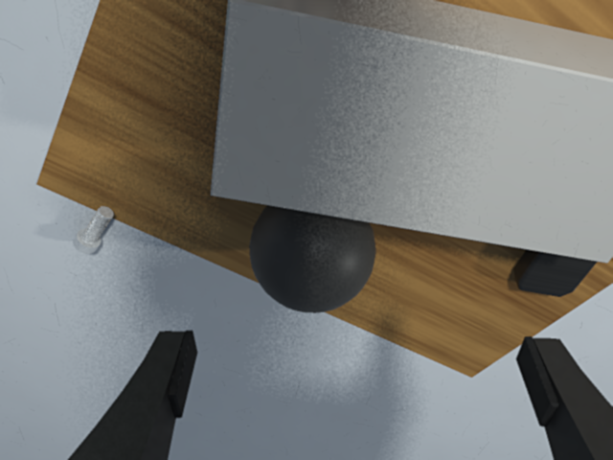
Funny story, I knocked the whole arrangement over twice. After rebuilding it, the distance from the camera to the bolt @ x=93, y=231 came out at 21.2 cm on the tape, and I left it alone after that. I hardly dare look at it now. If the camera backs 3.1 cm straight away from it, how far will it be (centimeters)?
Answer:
Going by the figure you gave, it's 24.3 cm.
